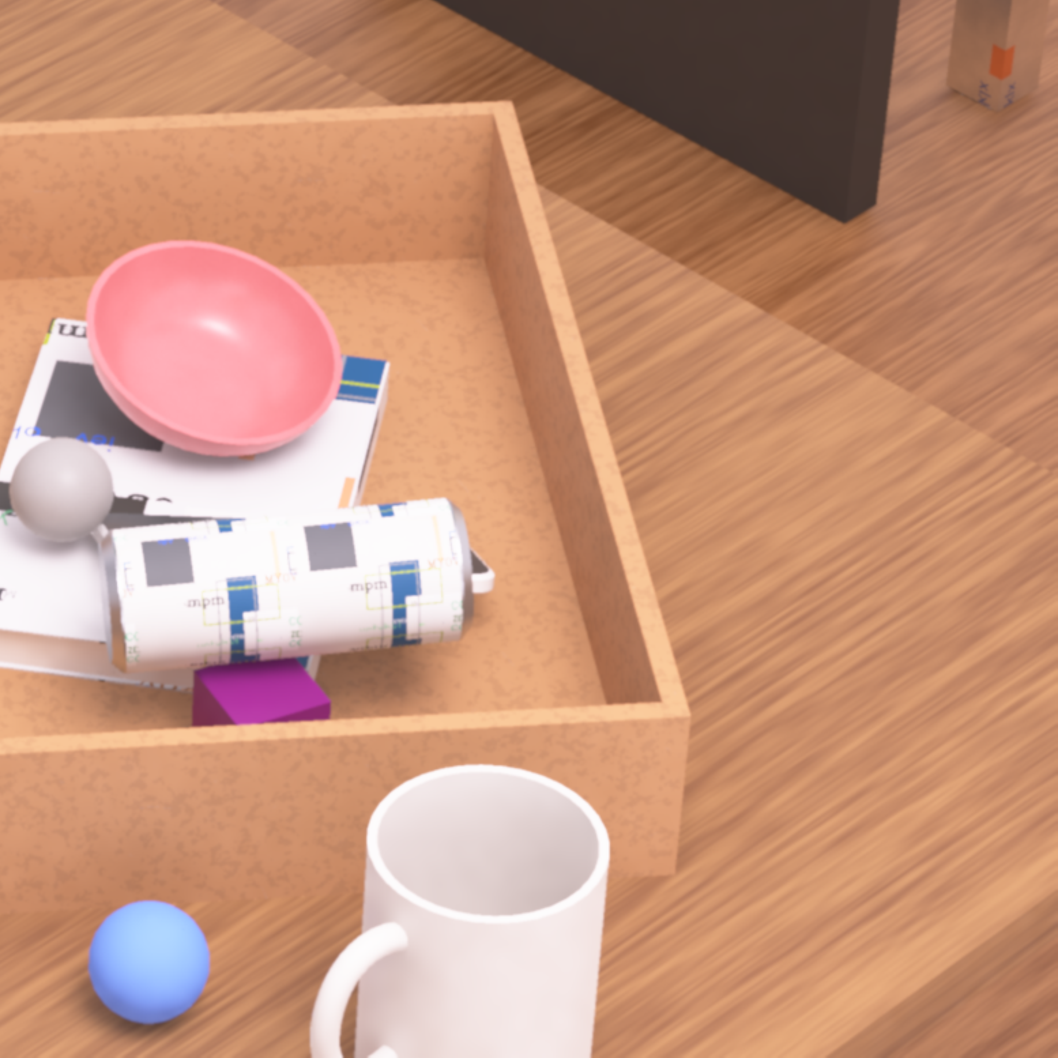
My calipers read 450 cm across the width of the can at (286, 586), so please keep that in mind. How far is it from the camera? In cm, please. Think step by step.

450 cm can't be right, so I'll go by the picture.
Actual size: about 5.3 cm
Opposite edges: (279, 515), (293, 657)
Size in pixels = sqrt((293 - 279)^2 + (657 - 515)^2) = 143 px
Focal length: about 6070 px
Depth = focal length * actual size / size in pixels = 6070 * 5.3 / 143 = 225.0 cm
